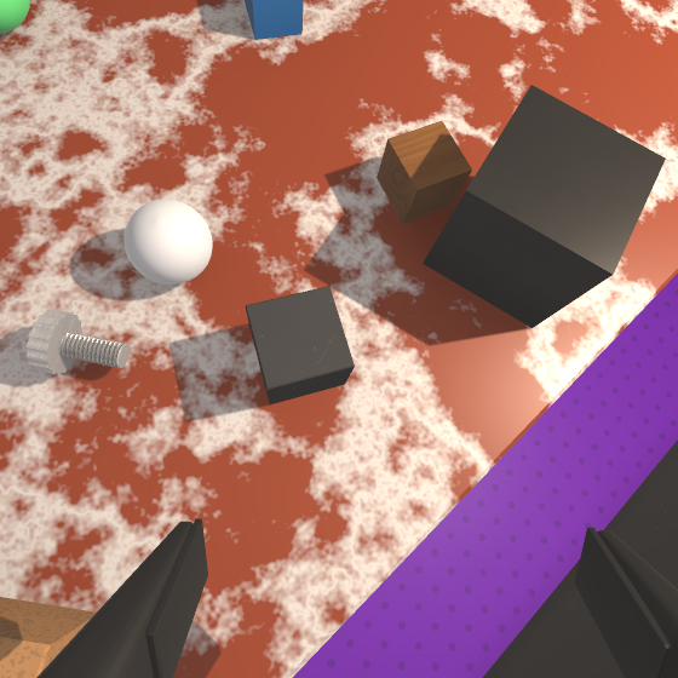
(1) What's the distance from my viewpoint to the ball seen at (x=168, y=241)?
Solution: The camera is 17.9 cm from the ball seen at (x=168, y=241).
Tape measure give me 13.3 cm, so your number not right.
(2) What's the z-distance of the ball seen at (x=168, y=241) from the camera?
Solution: The depth is 13.3 cm.
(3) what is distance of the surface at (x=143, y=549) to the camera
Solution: 13.1 cm.
